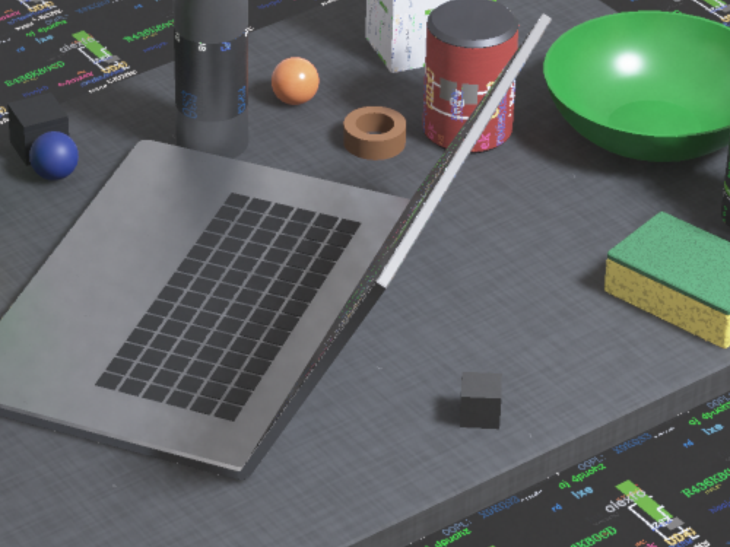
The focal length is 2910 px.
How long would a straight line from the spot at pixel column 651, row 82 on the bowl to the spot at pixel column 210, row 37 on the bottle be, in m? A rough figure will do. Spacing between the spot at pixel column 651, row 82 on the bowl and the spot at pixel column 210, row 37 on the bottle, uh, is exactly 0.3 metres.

0.3 metres

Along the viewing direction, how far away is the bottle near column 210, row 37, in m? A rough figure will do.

1.7 metres

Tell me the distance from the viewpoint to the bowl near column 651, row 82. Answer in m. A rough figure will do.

1.9 metres

